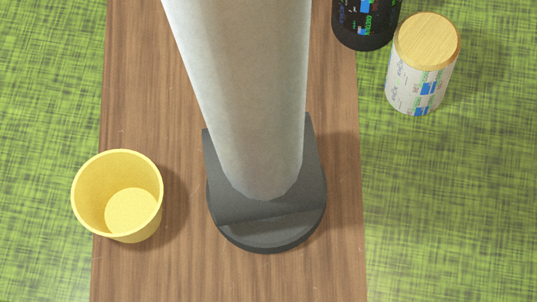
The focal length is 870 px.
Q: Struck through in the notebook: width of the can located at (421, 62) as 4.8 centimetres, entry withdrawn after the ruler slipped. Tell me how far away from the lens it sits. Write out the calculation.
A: Physical size ≈ 6.4 cm
Opposite edges: (391, 53), (451, 74)
Size in pixels = √((451 - 391)² + (74 - 53)²) = 64 px
Depth = focal length · physical size / size in pixels = 870 · 6.4 / 64 = 87.0 cm
